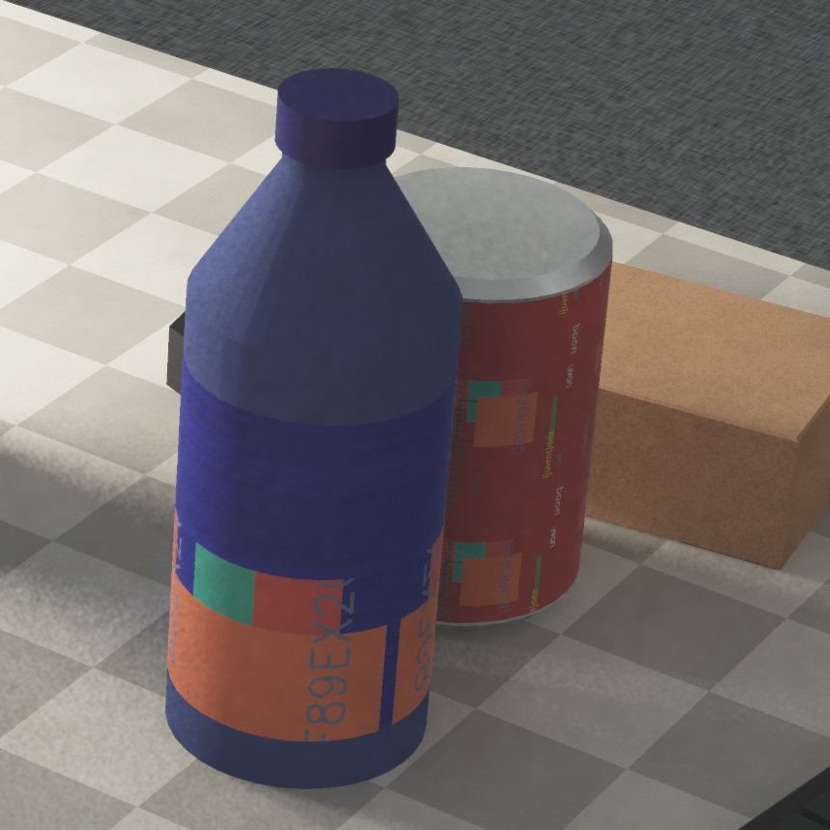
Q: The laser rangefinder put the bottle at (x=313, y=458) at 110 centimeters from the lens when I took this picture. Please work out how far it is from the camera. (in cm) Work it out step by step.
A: Depth = 110.0 cm (your figure)
Answer: 110.0 cm
